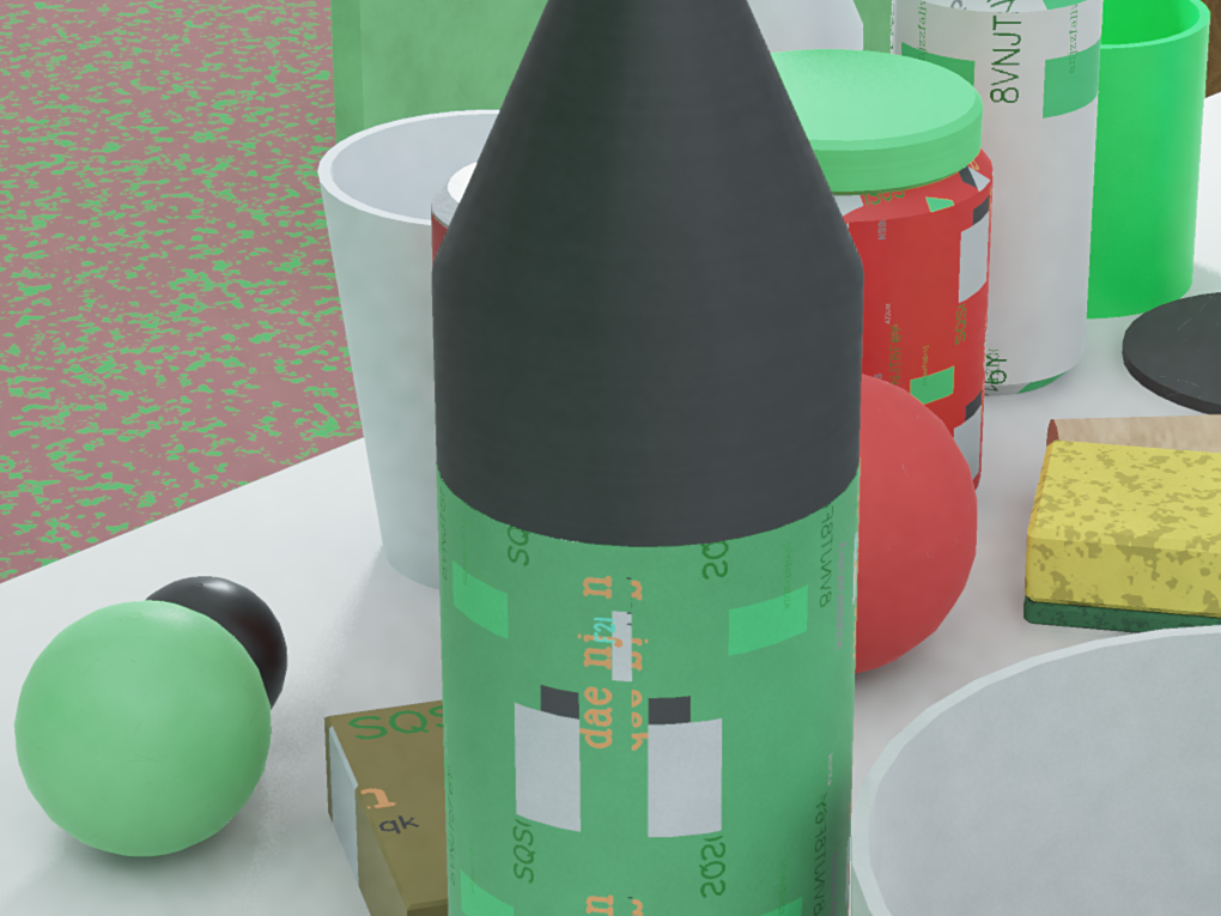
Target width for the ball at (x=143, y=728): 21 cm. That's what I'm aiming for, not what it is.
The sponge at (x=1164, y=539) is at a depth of 88.5 cm.
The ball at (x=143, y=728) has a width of 5.6 cm.
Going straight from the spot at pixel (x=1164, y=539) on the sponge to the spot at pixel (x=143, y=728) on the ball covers 26.9 cm.
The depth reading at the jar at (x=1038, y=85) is 98.9 cm.
